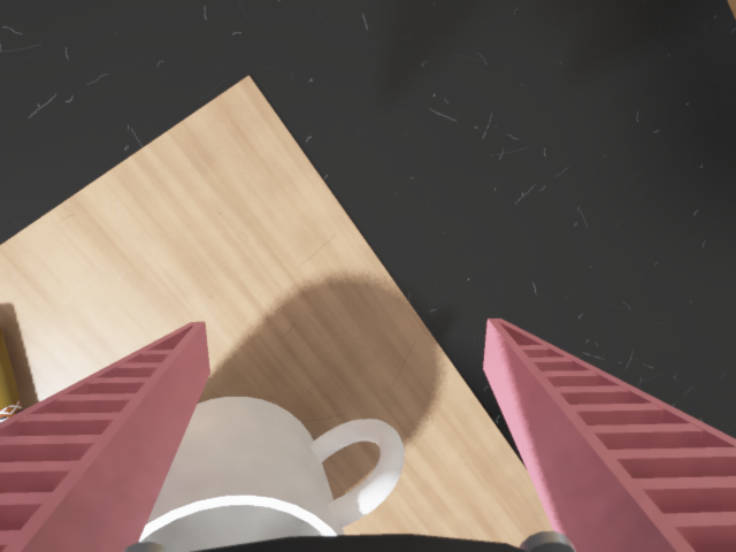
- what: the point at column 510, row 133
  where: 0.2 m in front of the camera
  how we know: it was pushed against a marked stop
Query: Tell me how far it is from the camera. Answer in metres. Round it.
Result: 0.2 m
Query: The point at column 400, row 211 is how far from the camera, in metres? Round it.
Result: 0.19 m
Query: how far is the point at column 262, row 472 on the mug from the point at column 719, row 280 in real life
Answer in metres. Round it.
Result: 0.22 m
